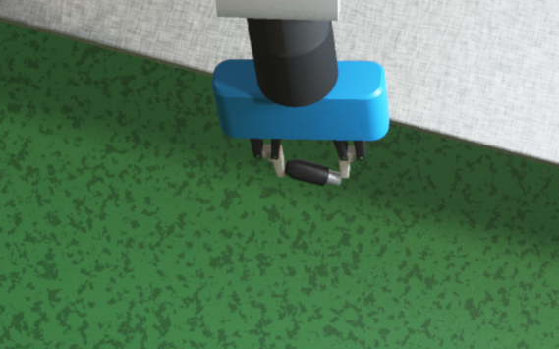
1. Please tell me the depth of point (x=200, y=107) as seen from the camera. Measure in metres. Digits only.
2.88
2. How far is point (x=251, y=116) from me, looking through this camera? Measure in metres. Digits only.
1.76
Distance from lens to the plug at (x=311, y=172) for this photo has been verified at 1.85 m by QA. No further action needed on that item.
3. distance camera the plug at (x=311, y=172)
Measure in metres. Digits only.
1.85
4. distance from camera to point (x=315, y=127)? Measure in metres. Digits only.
1.77
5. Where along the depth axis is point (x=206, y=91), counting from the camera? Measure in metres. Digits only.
2.89
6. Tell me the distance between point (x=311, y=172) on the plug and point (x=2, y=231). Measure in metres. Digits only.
1.11
